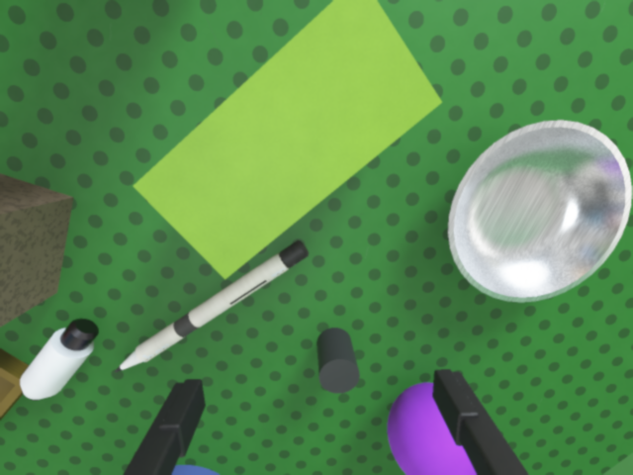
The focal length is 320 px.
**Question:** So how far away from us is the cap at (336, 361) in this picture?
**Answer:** ~17.4 centimetres.

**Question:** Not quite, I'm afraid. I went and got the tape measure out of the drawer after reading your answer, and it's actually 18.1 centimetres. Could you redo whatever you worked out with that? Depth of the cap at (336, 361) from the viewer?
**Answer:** 18.1 centimetres.

